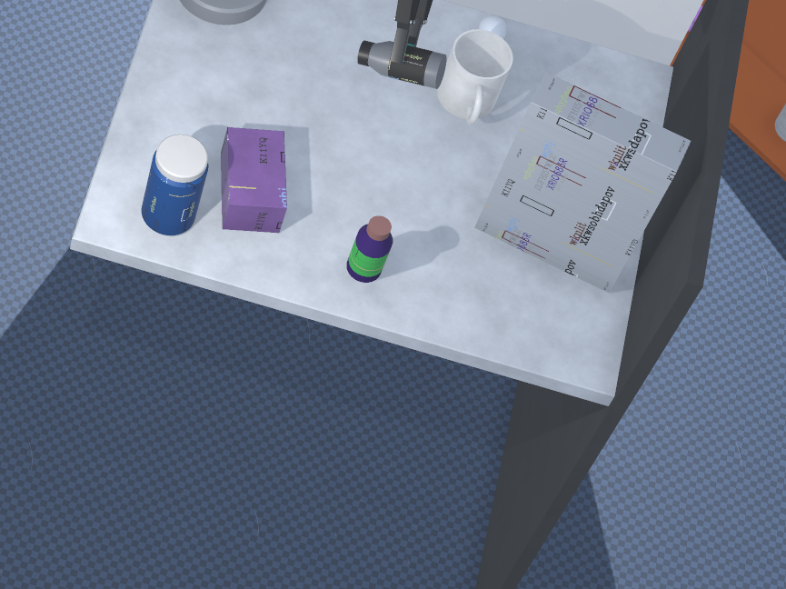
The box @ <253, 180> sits 3.16 metres from the camera.
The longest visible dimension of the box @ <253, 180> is 0.14 metres.
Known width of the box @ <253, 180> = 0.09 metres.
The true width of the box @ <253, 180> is 0.09 metres.
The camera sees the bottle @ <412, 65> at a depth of 3.1 metres.
